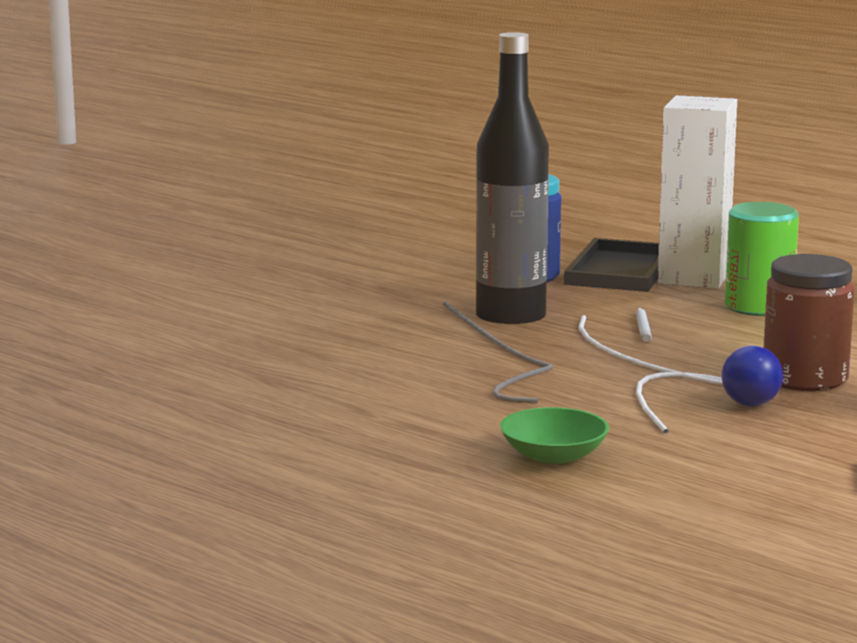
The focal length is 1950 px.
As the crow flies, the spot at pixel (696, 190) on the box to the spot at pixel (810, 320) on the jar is 0.4 metres.
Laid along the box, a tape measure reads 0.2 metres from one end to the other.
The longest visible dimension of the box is 0.2 metres.
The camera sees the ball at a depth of 1.7 metres.
